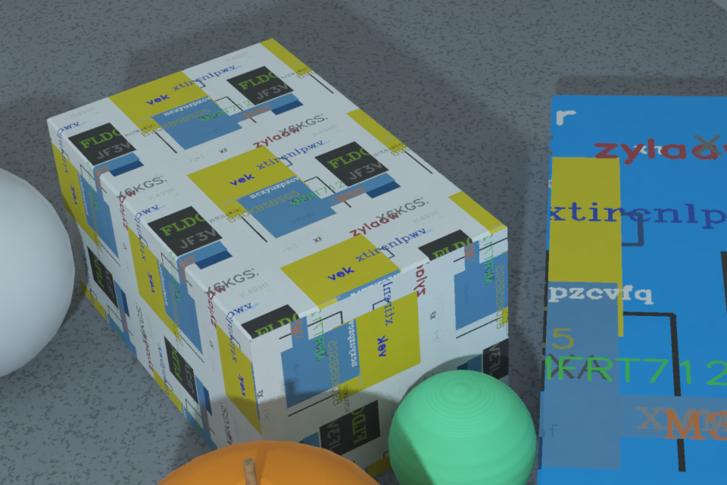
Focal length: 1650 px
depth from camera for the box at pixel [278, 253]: approx. 43.7 cm
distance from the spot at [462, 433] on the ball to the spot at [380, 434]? approx. 3.7 cm
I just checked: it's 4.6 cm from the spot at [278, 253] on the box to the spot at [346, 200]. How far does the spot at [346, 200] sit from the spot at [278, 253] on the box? 4.6 cm
